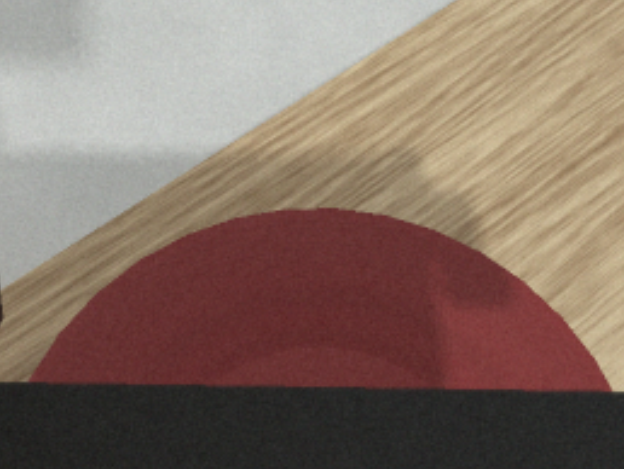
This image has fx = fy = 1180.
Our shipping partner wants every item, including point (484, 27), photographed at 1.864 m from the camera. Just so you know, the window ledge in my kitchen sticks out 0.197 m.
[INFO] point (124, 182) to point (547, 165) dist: 0.118 m
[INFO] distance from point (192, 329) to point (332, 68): 0.096 m
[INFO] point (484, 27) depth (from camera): 0.353 m
